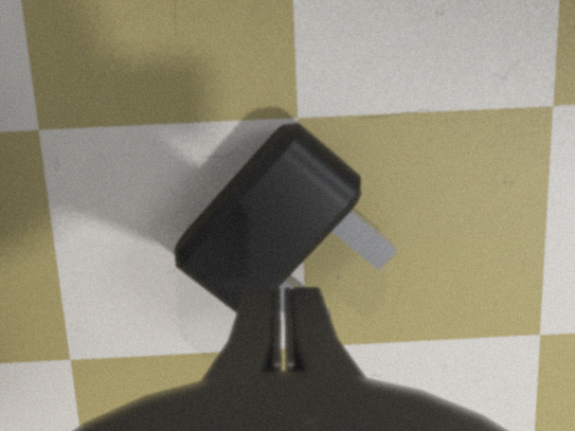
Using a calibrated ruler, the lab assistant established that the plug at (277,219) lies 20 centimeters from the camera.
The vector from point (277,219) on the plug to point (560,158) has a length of 7.1 centimeters.
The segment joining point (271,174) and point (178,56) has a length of 3.5 centimeters.
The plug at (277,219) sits 20 centimeters from the camera.
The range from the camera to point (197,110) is 20.7 centimeters.
